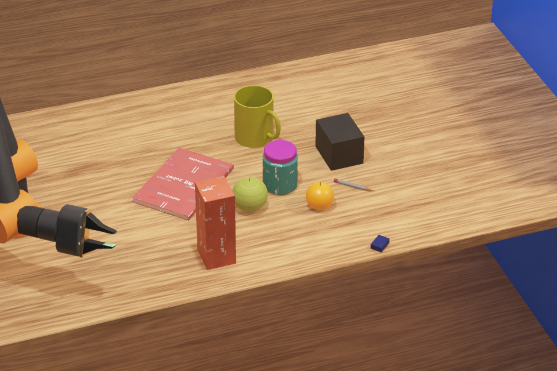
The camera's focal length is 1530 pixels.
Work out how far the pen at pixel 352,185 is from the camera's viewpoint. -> 3.4 metres
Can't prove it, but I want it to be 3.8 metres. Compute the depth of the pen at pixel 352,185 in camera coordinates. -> 3.4 metres
